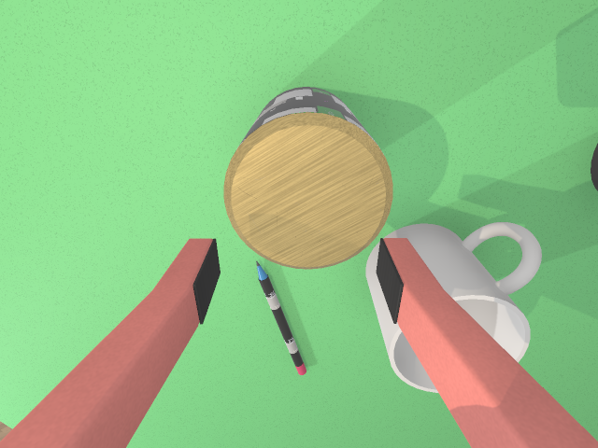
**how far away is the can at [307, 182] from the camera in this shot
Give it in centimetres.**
around 13.7 cm

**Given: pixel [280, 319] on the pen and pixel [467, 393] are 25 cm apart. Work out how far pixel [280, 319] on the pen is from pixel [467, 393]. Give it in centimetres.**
25 cm

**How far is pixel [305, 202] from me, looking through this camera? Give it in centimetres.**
around 14.1 cm

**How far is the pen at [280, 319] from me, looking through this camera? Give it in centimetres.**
around 30.6 cm

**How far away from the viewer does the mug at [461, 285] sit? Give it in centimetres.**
around 19.8 cm

